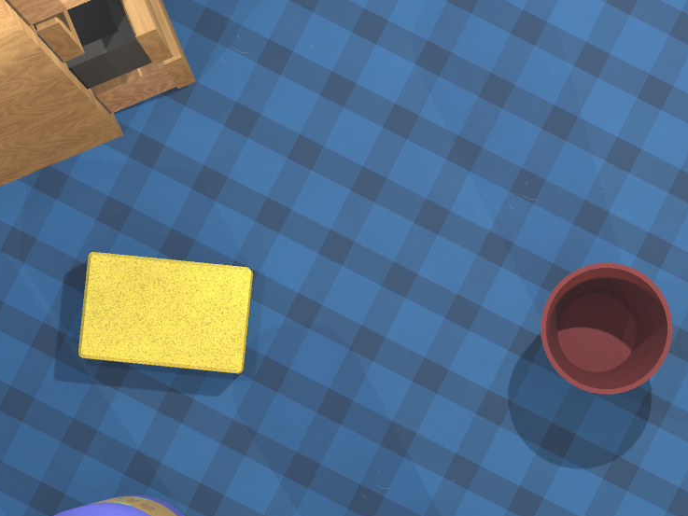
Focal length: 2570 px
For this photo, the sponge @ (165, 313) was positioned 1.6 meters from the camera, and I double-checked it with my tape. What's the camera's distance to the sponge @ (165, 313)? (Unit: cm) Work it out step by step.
Distance ≈ 160.0 cm, as given
There's nothing to calculate: the depth is 160.0 cm.
